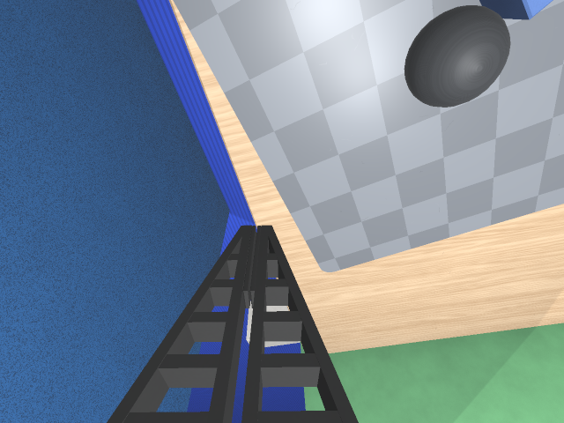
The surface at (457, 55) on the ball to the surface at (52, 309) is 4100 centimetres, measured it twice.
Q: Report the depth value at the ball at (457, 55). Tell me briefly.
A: Roughly 17.1 centimetres.
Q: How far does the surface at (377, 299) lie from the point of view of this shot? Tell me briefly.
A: Roughly 44.4 centimetres from the viewpoint.
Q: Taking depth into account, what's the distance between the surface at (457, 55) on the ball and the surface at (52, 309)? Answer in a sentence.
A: That 4100 centimetres doesn't fit this picture. I'd estimate 48.4 centimetres.
